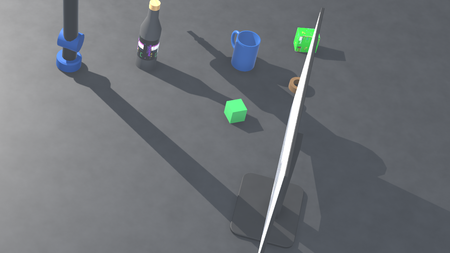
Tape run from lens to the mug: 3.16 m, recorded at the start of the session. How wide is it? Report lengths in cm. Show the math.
Depth = 316.0 cm (your figure)
Opposite edges: (233, 50), (257, 51)
Size in pixels = sqrt((257 - 233)**2 + (51 - 50)**2) = 24 px
Focal length ~ 1080 px
Real size = depth * size in pixels / focal length = 316.0 * 24 / 1080 = 7.0 cm
